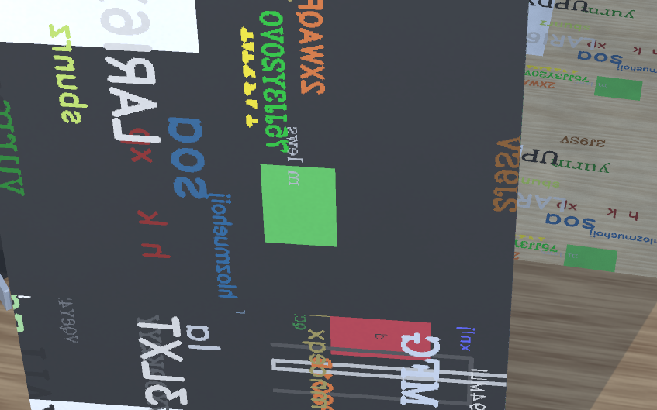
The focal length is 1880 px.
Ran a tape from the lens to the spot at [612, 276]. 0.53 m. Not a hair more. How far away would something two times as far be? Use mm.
That would be 1060 millimetres.

